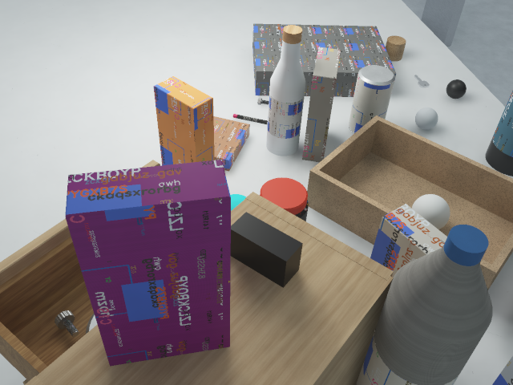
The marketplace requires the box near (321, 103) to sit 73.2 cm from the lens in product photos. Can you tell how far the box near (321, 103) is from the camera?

It's roughly 87.9 cm from the lens.

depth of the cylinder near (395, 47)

I'd say 121.2 cm.

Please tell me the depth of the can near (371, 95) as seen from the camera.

It's 95.4 cm away.

